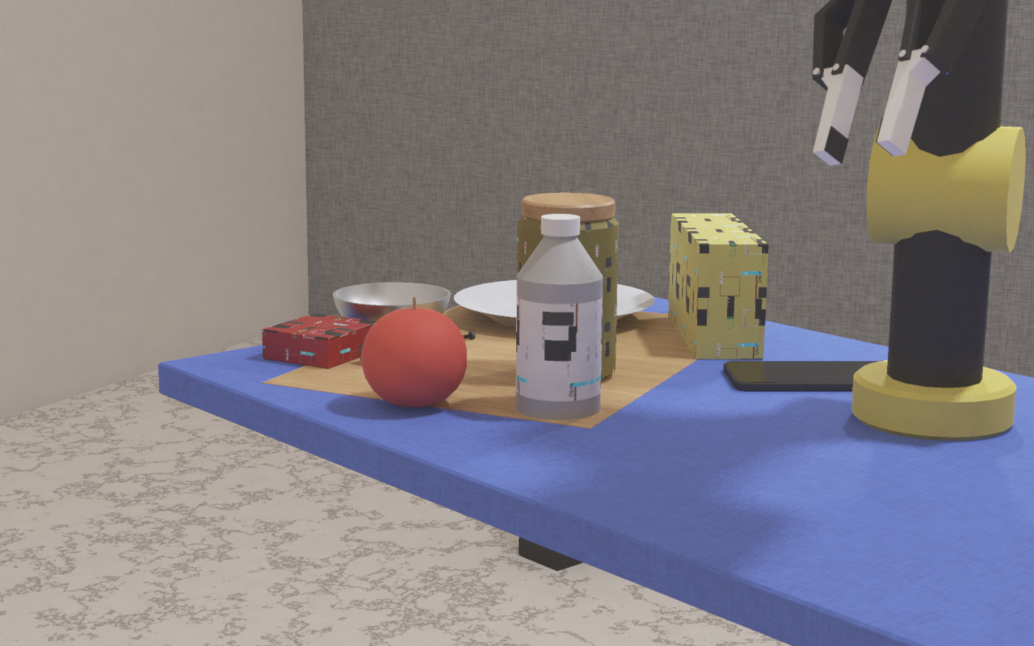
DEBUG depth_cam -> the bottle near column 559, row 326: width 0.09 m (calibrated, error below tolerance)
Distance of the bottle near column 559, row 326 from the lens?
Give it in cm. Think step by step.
Actual span ≈ 9.0 cm (from the question)
Endpoints: (516, 316), (602, 316)
Span in the image = 602 − 516 = 86 px
Focal length ≈ 1590 px
Distance = focal length × actual span / span in the image = 1590 × 9.0 / 86 = 166.4 cm
